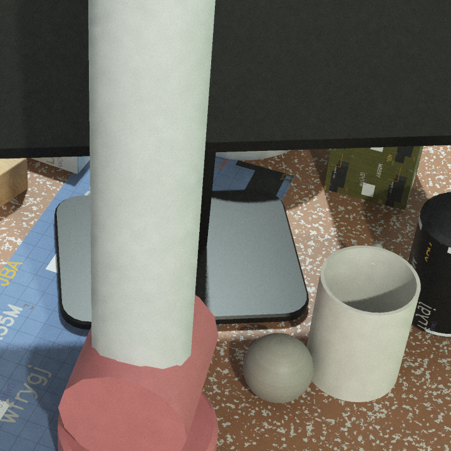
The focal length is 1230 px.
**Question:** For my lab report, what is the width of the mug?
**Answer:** 7.6 centimetres

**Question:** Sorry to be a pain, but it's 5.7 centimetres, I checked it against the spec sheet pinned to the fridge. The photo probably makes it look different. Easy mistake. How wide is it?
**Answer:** 5.7 centimetres

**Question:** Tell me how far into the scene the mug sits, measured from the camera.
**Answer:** 71.7 centimetres

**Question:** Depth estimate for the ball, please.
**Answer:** 72.4 centimetres

